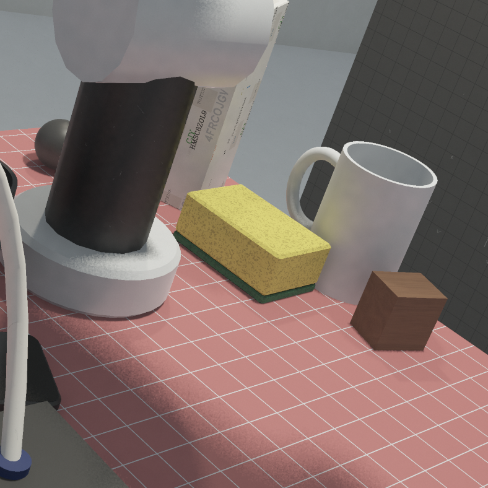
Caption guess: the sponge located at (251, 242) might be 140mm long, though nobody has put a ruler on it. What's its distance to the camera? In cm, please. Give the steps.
True size ≈ 11.2 cm
Edges: (185, 199), (314, 286)
Apparent size = √((314 − 185)² + (286 − 199)²) = 156 px
Focal length ≈ 1210 px
Depth = focal length × true size ÷ apparent size = 1210 × 11.2 ÷ 156 = 86.9 cm
